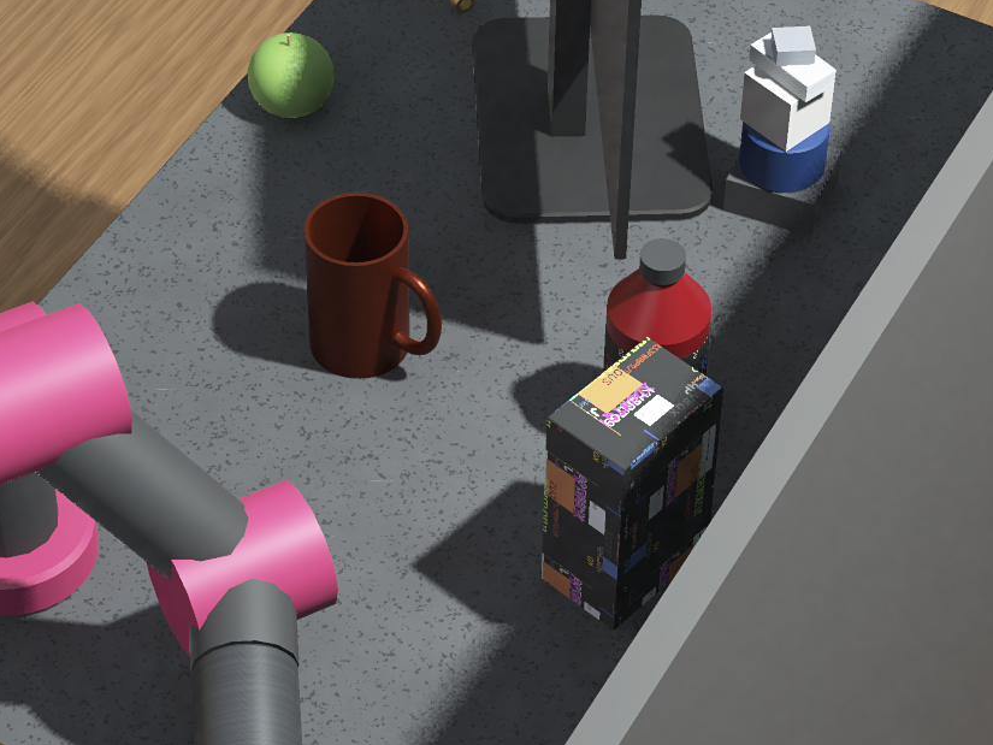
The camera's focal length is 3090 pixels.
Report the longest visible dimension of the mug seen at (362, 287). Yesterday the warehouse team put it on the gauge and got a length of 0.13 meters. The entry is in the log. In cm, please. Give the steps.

Real size = 13.0 cm (as stated)
There's nothing to calculate: the length is 13.0 cm.
